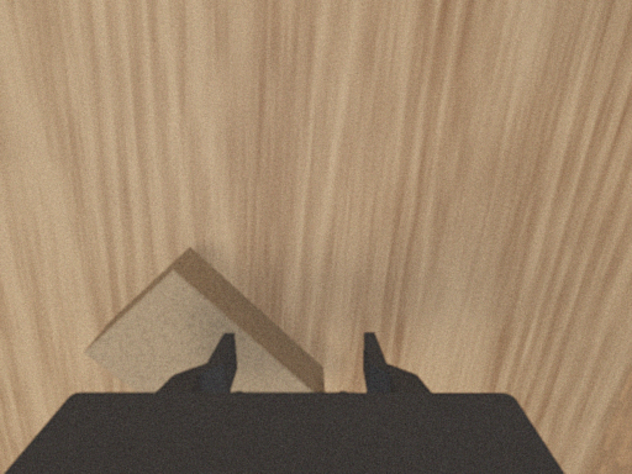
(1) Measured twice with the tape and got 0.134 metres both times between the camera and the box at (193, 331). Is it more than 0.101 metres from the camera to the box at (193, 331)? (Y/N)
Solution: Y.
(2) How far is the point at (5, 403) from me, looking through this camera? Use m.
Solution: 0.167 metres.
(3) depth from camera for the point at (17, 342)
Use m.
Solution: 0.158 metres.
